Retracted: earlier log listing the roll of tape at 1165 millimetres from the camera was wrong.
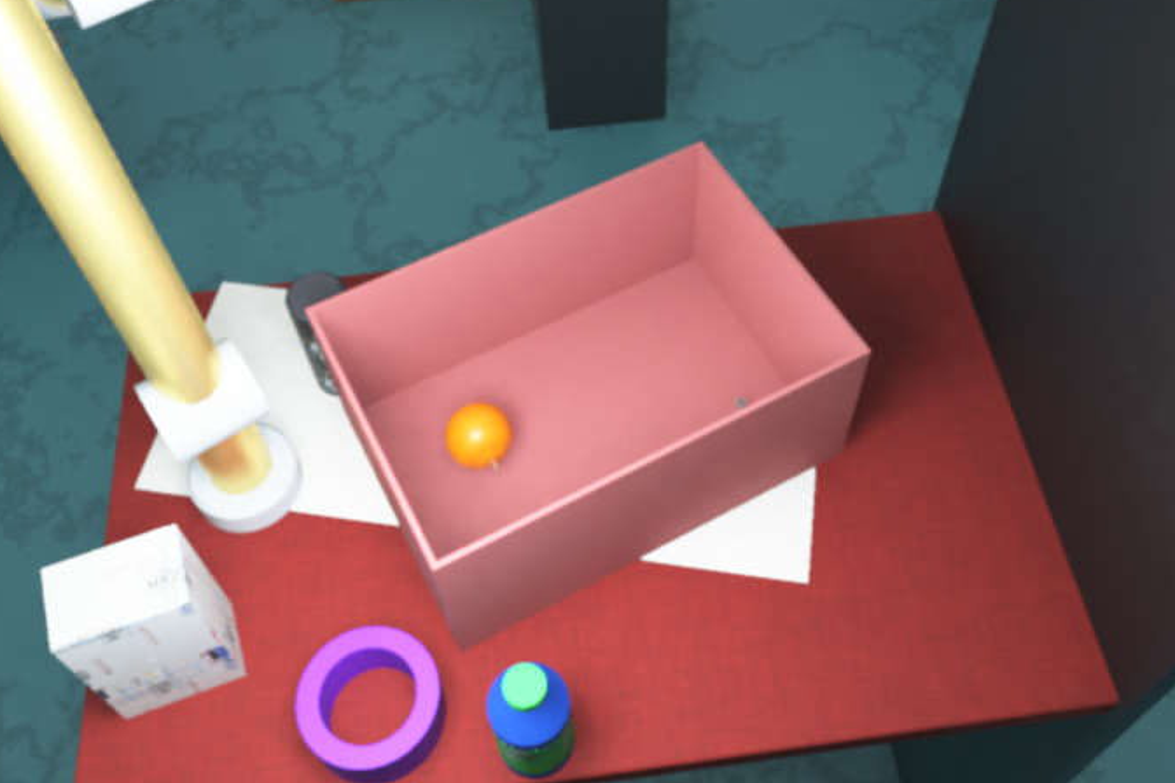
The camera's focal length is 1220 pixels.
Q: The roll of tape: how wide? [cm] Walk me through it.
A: Distance from the camera ≈ 93.5 cm
Endpoints: (307, 739), (435, 674)
Span in the image = √((435 − 307)² + (739 − 674)²) = 144 px
Physical span = distance from the camera × span in the image / focal length = 93.5 × 144 / 1220 = 11.0 cm
